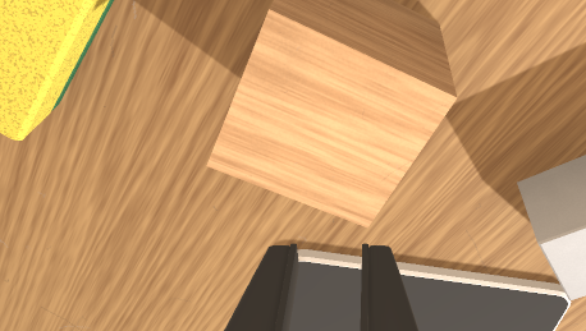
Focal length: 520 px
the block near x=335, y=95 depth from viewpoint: 149 millimeters
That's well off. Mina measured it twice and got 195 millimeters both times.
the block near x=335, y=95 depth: 195 millimeters
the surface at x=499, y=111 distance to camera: 271 millimeters
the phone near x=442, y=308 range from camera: 357 millimeters
